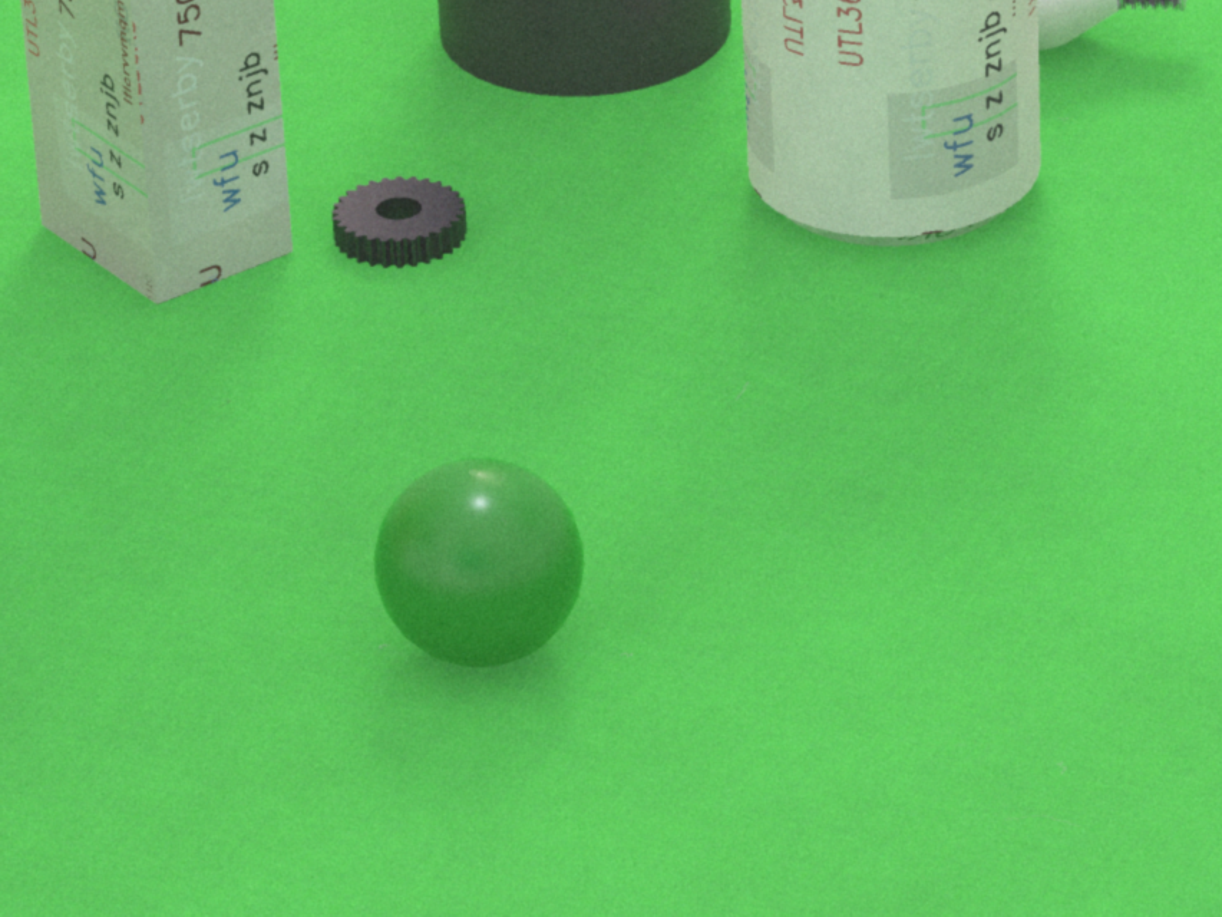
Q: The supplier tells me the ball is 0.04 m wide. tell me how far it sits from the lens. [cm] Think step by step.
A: Actual size ≈ 4.0 cm, as given
Edges: (404, 636), (552, 487)
Apparent size = √((552 - 404)² + (636 - 487)²) = 210 px
Focal length ≈ 7550 px
Depth = focal length × actual size / apparent size = 7550 × 4.0 / 210 = 143.8 cm
